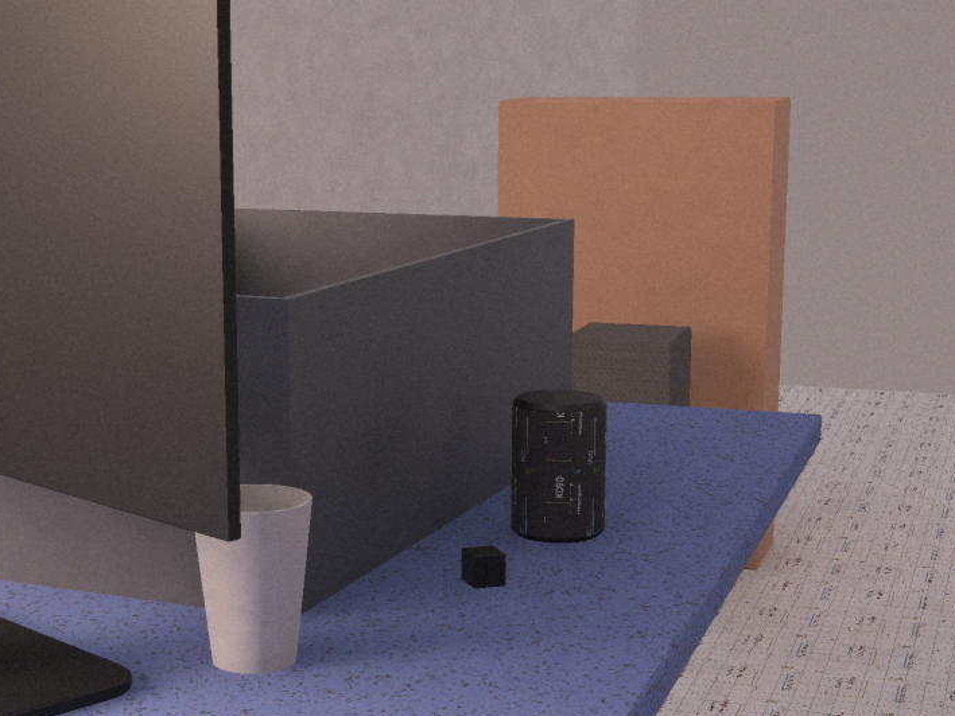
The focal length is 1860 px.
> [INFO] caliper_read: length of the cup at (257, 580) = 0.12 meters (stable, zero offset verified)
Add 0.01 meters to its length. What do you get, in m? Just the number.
0.13
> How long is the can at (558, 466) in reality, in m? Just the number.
0.12
